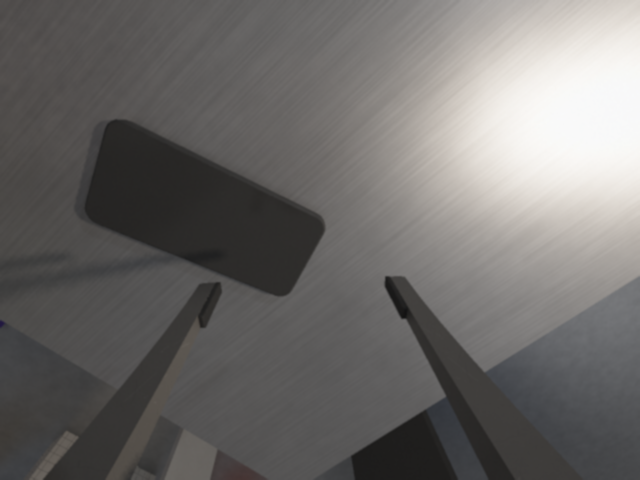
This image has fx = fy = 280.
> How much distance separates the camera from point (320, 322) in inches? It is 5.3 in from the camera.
5.3
